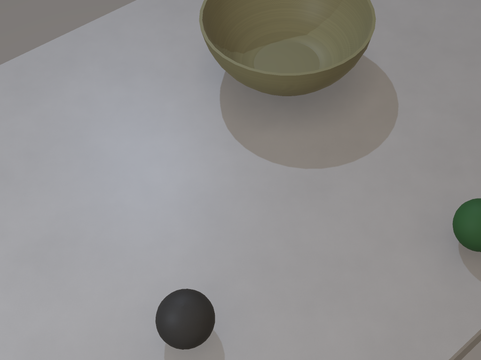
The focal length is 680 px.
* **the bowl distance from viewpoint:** 0.72 m
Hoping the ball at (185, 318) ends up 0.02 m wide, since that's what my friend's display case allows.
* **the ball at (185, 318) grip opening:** 0.04 m
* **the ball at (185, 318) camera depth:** 0.47 m
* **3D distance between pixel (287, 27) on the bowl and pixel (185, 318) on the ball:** 0.36 m
